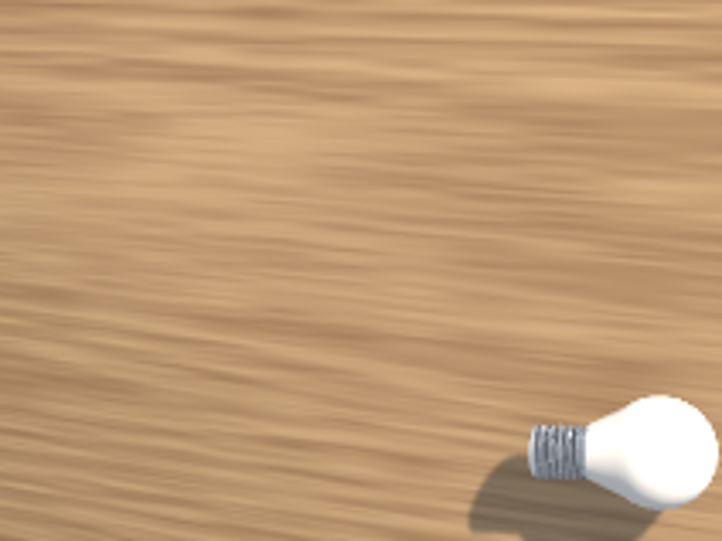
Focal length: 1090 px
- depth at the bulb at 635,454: 211 mm
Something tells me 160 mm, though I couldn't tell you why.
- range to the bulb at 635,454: 211 mm
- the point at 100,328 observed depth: 277 mm
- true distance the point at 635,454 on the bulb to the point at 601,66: 76 mm
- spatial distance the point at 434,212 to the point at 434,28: 38 mm
